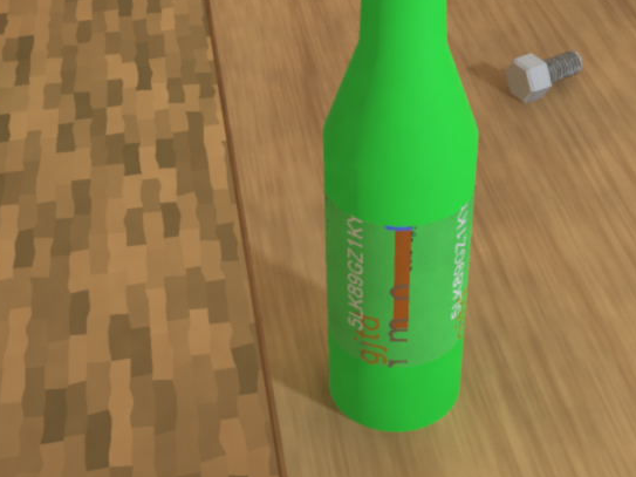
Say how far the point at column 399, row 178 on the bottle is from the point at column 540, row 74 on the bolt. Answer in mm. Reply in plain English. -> I'd say 308 millimetres.
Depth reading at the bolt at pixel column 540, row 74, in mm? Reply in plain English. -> 694 millimetres or so.
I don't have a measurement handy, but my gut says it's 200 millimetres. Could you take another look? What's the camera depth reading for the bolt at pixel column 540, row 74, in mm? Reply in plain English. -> Roughly 694 millimetres from the viewpoint.
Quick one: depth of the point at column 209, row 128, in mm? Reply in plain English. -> It's 1805 millimetres away.
